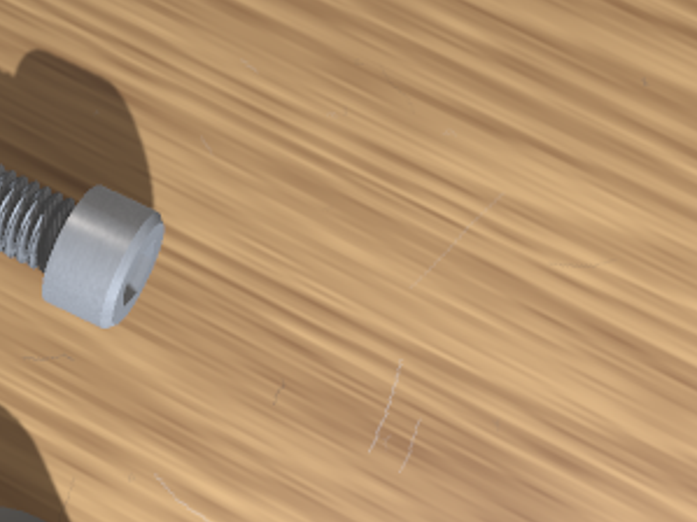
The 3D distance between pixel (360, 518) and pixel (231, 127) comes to 82 millimeters.
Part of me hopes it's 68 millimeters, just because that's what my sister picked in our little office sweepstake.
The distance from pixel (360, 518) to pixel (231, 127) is 82 millimeters.
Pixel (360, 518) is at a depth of 237 millimeters.
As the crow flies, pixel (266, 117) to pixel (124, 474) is 77 millimeters.
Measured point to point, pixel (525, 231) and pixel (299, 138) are 48 millimeters apart.
